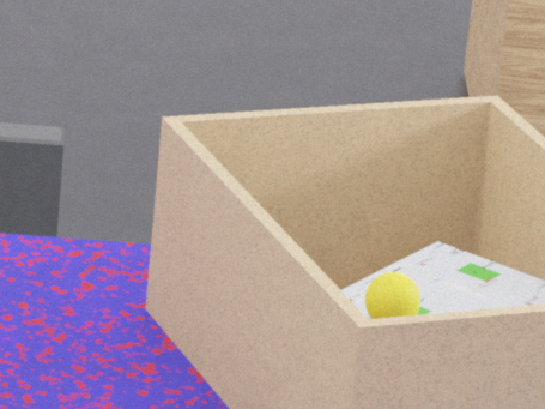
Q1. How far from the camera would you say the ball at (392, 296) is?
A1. 2.94 meters

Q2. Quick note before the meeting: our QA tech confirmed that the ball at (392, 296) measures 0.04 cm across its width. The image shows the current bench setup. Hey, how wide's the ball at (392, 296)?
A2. That 0.04 cm doesn't fit this picture. I'd estimate 0.04 meters.

